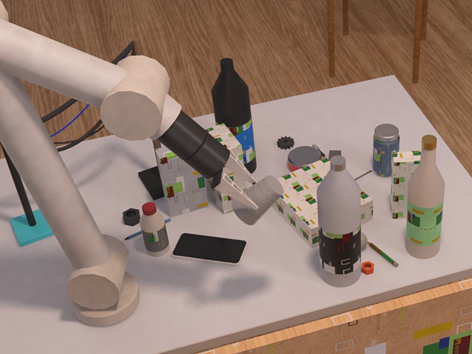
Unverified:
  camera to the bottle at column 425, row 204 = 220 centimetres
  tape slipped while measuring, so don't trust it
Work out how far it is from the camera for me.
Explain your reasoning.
Actual span ≈ 7.4 cm
Endpoints: (408, 195), (444, 197)
Span in the image = sqrt((444 - 408)^2 + (197 - 195)^2) = 36 px
Focal length ≈ 820 px
Depth = focal length * actual span / span in the image = 820 * 7.4 / 36 = 168.6 cm
